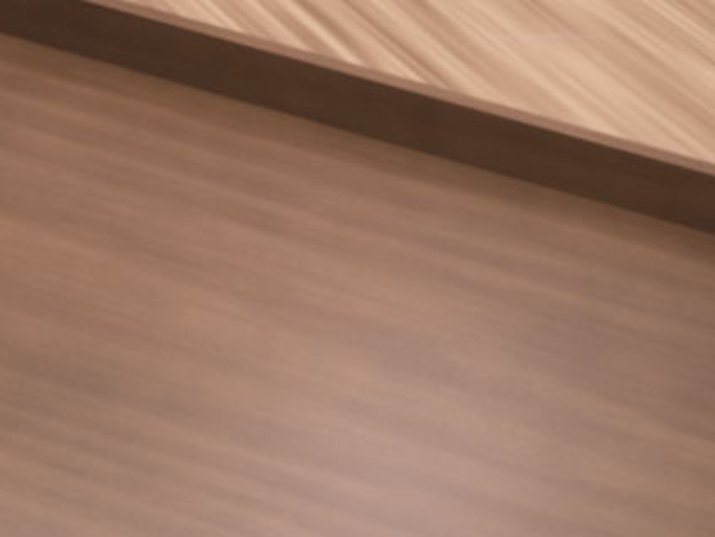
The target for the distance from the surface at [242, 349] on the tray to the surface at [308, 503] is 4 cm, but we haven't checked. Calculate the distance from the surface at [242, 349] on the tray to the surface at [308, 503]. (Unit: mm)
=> 33 millimetres
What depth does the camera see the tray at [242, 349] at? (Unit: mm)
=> 167 millimetres
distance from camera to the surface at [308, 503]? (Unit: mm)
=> 153 millimetres
